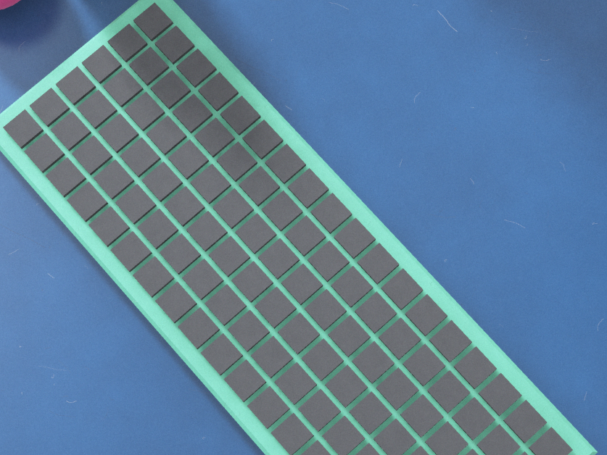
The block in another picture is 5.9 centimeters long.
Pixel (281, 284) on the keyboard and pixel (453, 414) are 11.5 centimeters apart.
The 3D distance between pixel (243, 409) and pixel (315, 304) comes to 6.7 centimeters.
